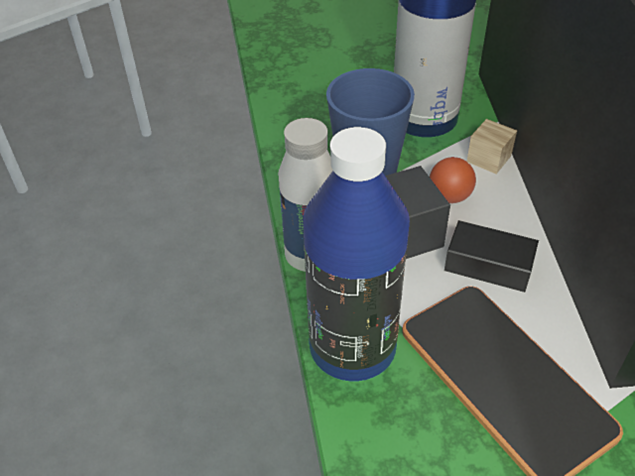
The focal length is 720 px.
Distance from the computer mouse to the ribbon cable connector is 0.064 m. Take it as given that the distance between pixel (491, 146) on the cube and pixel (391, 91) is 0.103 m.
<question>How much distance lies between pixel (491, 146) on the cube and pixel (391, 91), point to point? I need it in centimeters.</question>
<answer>10.3 centimeters</answer>
